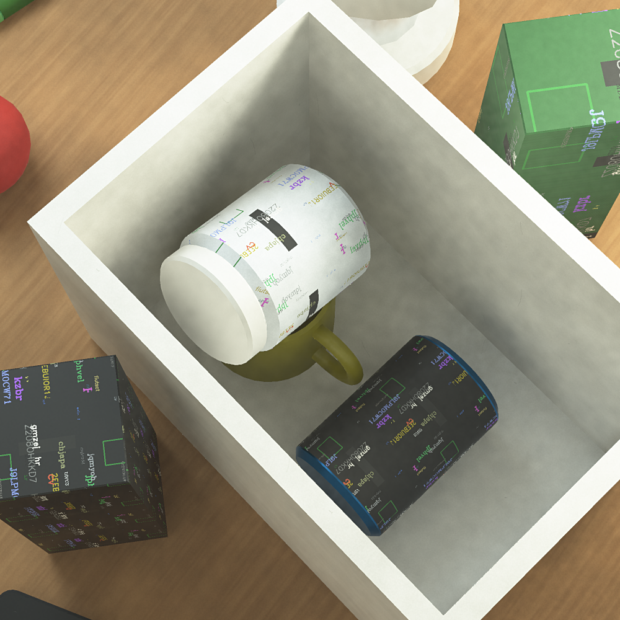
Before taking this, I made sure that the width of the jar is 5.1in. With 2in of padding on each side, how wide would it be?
9.1in
